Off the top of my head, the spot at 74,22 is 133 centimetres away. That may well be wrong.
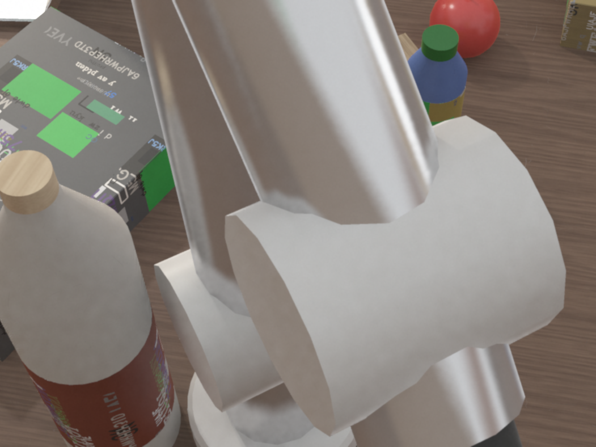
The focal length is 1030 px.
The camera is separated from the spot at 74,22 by 96 centimetres.
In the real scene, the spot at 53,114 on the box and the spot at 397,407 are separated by 57 centimetres, point to point.
